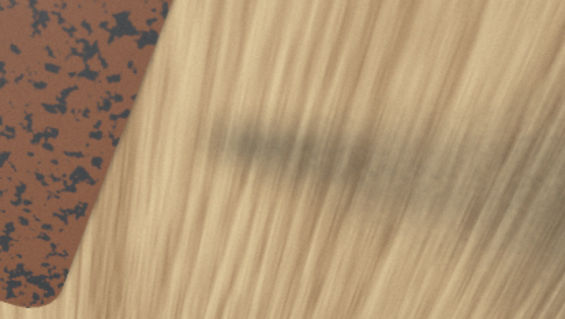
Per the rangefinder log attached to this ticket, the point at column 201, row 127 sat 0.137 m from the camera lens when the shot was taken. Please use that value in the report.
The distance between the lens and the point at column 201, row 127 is 0.137 m.
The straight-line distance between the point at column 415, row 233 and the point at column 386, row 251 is 0.009 m.
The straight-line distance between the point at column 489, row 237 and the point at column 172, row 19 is 0.094 m.
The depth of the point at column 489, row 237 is 0.157 m.
